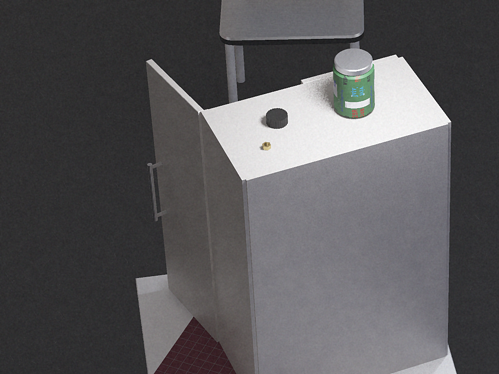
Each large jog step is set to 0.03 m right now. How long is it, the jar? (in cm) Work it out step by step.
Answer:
Depth ≈ 428.4 cm
Edge pixels: (353, 48), (354, 117)
Apparent size = √((354 - 353)² + (117 - 48)²) = 69 px
Focal length ≈ 2110 px
Actual size = depth · apparent size / focal length = 428.4 · 69 / 2110 = 14.0 cm
